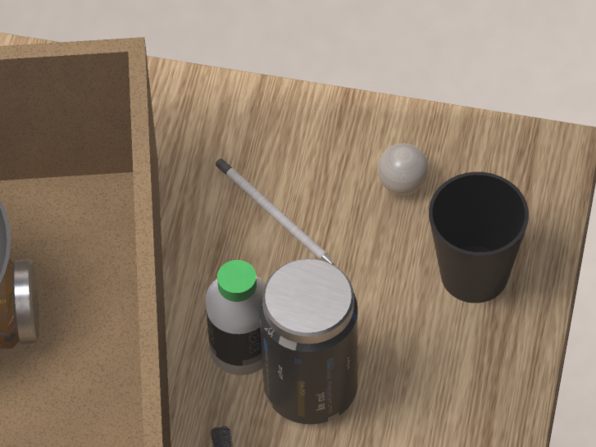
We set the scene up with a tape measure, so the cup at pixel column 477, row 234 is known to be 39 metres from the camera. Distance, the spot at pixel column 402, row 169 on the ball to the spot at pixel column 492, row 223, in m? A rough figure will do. About 0.1 metres
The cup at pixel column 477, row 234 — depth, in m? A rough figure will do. Roughly 2.2 metres. The 39 metres figure must have the wrong number or unit.
